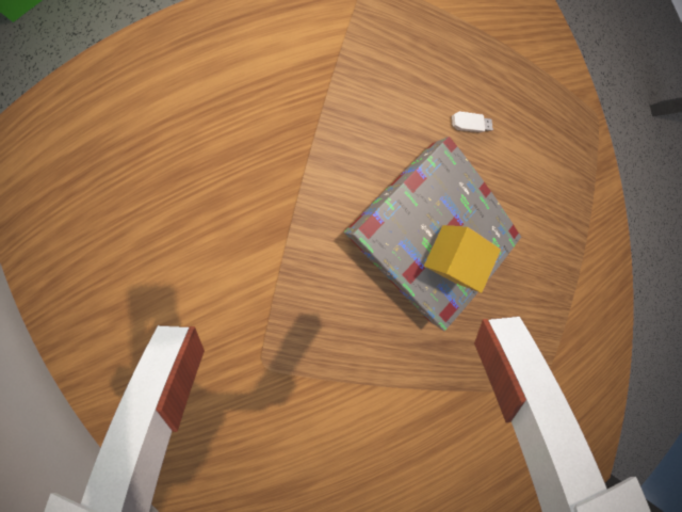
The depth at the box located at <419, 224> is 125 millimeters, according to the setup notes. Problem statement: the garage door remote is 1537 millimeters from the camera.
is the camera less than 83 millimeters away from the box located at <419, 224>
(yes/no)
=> no
